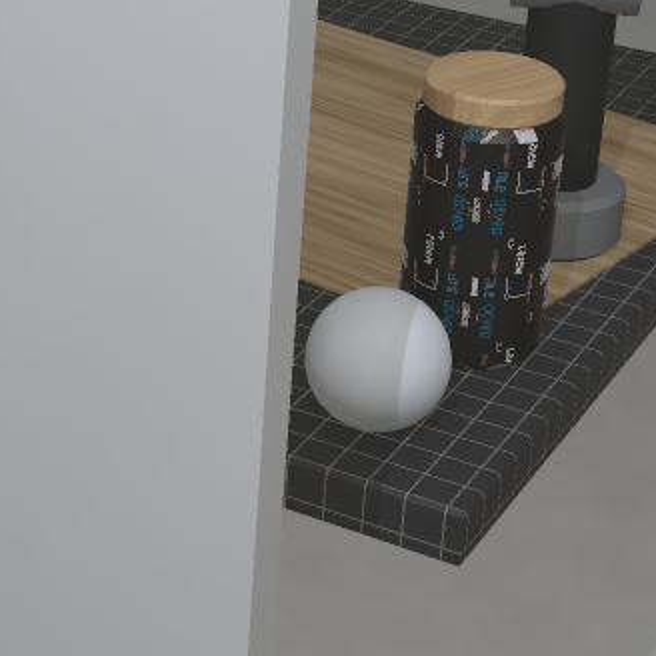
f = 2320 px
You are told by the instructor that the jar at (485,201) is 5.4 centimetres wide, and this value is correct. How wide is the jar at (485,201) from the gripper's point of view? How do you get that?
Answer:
Real span = 5.4 cm (as stated)
No estimate is needed, so the answer is 5.4 cm.
